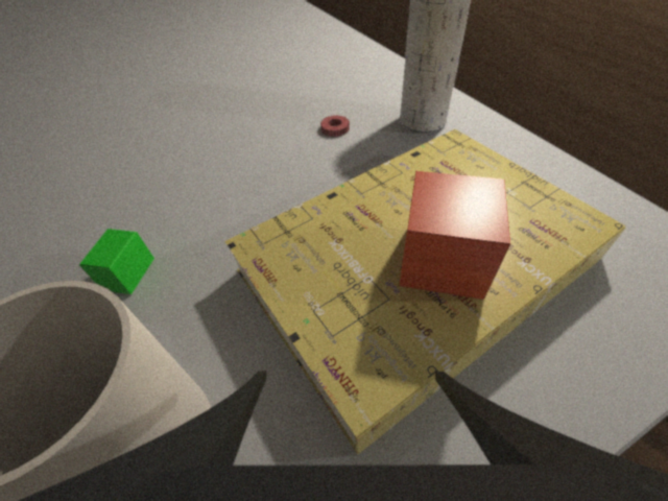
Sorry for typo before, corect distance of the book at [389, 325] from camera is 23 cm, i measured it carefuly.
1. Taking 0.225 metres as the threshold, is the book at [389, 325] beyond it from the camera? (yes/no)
yes
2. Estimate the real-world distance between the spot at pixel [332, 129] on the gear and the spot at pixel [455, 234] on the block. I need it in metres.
about 0.271 metres
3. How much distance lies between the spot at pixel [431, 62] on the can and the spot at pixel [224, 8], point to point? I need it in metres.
about 0.598 metres
